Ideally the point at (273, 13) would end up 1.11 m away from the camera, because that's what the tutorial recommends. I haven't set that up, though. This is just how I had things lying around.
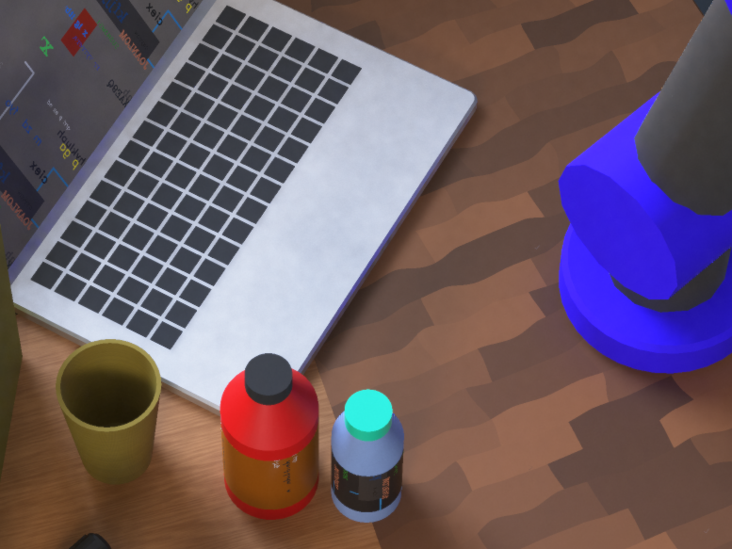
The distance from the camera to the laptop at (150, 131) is 2.17 m.
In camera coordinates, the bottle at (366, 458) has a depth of 1.96 m.
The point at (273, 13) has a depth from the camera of 2.22 m.
